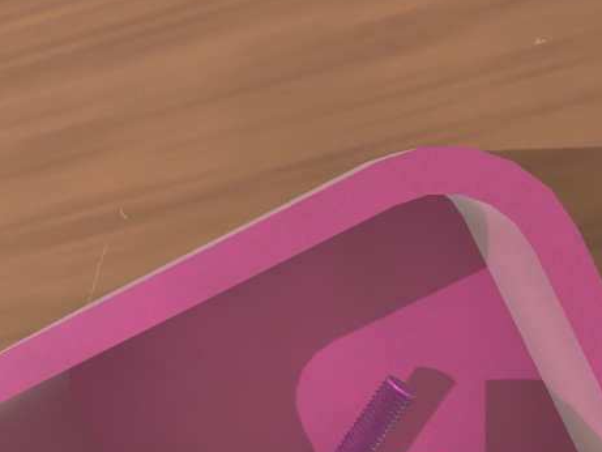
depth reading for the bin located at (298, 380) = 17.2cm.
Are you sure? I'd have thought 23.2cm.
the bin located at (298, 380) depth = 17.2cm.
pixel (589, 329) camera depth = 10.3cm.
